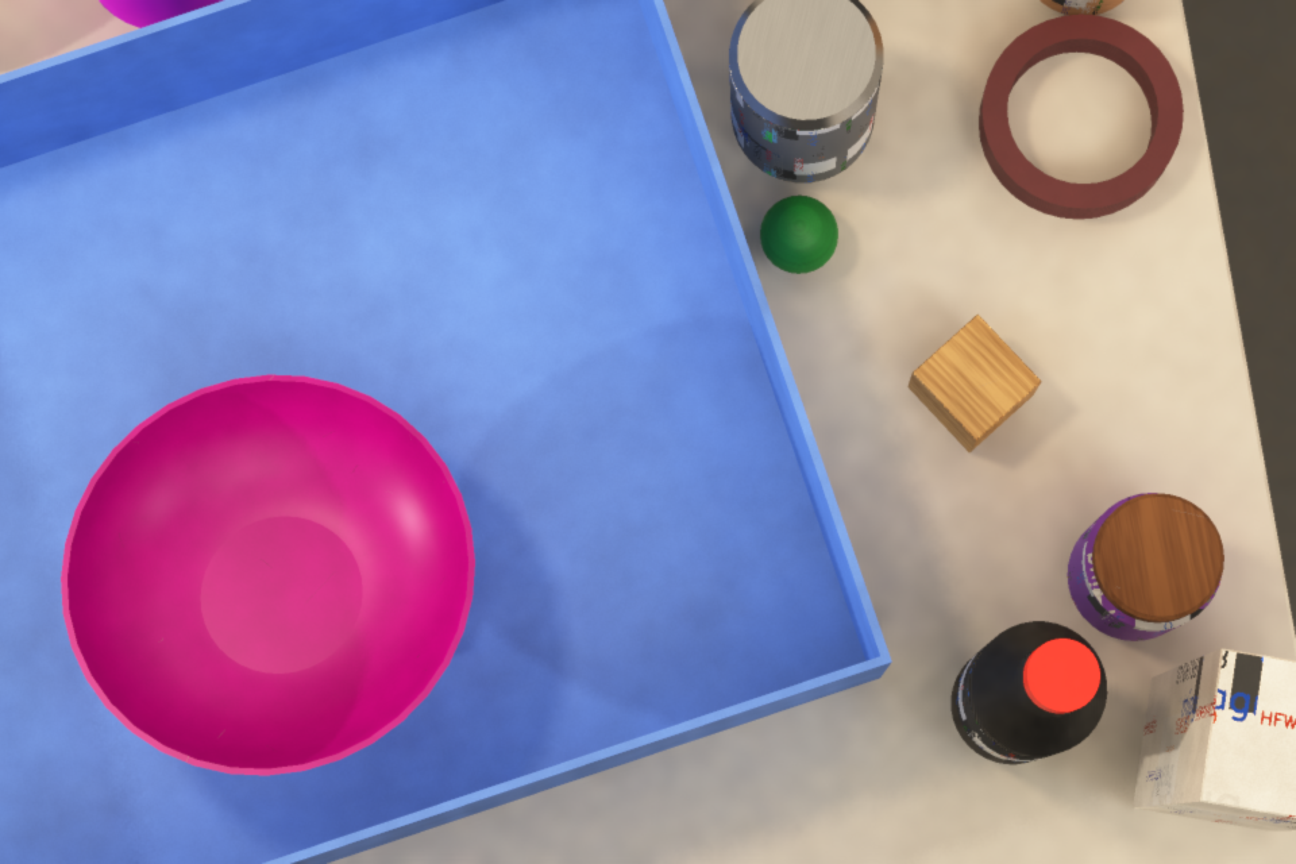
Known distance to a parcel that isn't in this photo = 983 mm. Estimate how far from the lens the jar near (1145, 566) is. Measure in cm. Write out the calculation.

Actual span ≈ 6.3 cm
Edge pixels: (1098, 519), (1195, 616)
Span in the image = √((1195 − 1098)² + (616 − 519)²) = 137 px
Focal length ≈ 2640 px
Distance = focal length × actual span ÷ span in the image = 2640 × 6.3 ÷ 137 = 121.4 cm
